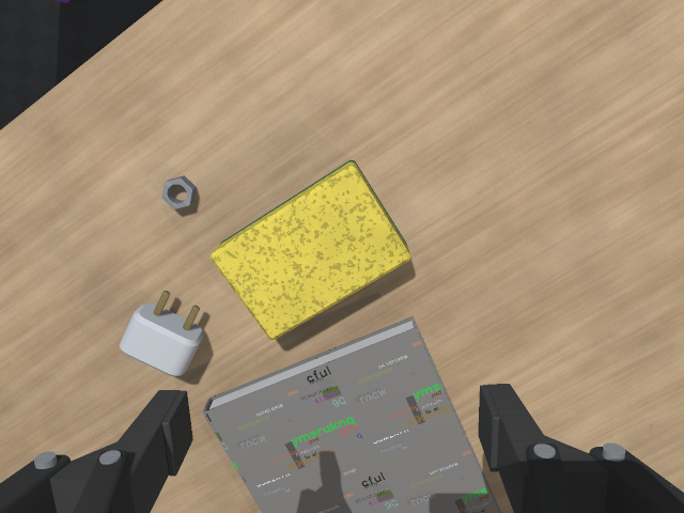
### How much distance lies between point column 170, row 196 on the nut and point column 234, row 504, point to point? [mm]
~216 millimeters.

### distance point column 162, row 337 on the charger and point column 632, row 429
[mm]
~297 millimeters.

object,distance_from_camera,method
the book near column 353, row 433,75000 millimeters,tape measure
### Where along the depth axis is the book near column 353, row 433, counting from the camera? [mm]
Roughly 355 millimeters. The 75000 millimeters figure must have the wrong number or unit.

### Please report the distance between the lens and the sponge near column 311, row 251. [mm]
~313 millimeters.

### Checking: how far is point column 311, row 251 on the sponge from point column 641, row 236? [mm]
~190 millimeters.

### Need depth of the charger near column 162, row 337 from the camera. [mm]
~330 millimeters.

